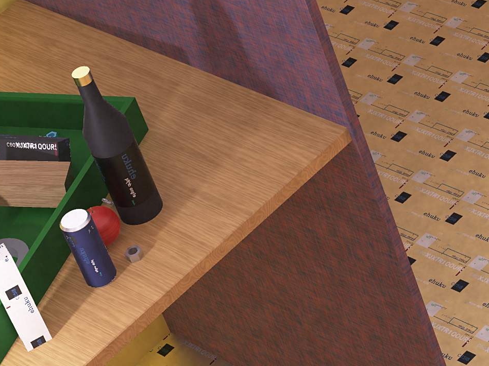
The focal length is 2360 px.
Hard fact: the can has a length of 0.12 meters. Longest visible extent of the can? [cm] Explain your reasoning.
Actual span = 12.0 cm (from the question)
No estimate is needed, so the answer is 12.0 cm.
